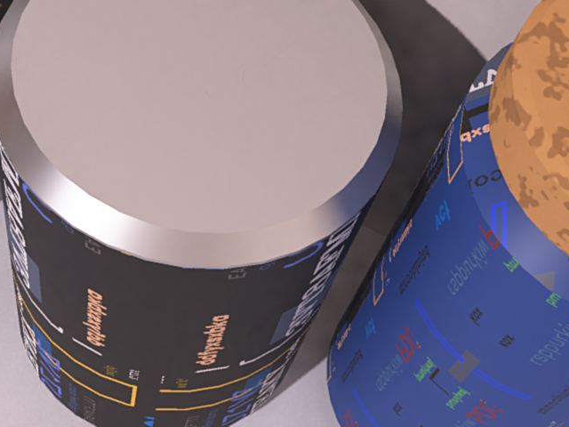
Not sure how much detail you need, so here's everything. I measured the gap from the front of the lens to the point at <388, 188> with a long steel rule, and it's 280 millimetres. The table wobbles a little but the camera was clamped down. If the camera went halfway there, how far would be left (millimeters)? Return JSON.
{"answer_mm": 140}

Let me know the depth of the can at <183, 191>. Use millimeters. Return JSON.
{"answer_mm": 170}

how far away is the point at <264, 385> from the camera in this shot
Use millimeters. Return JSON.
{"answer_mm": 246}

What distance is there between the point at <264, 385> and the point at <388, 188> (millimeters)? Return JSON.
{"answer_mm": 67}

